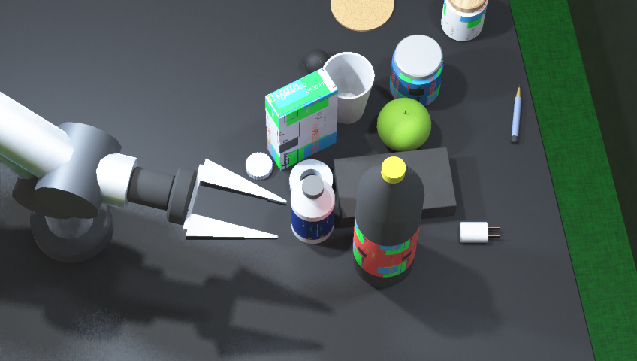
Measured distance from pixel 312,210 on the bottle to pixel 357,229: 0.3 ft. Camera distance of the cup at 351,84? The depth is 8.9 ft.
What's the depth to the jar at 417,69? 8.6 ft.
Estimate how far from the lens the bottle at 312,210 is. That's 8.3 ft.
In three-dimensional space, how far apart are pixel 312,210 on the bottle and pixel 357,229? I get 0.3 ft.
